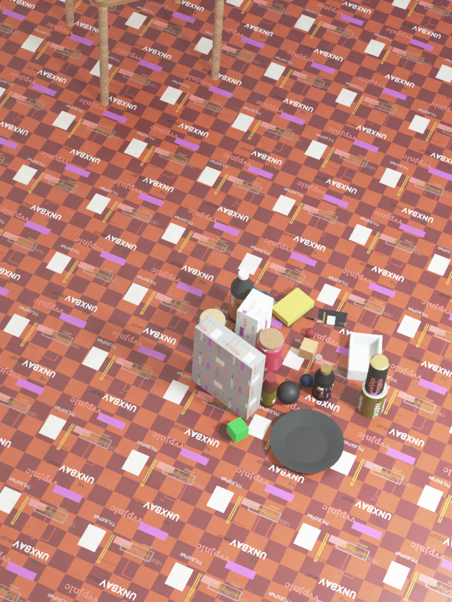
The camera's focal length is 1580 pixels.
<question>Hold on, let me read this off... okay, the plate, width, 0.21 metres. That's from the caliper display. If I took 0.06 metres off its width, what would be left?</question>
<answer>0.15 metres</answer>
